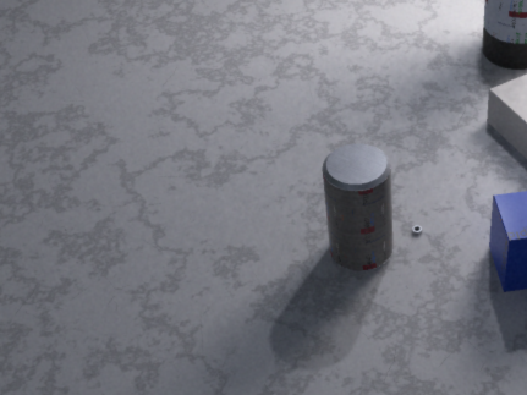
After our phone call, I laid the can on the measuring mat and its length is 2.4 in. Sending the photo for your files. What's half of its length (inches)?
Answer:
1.2
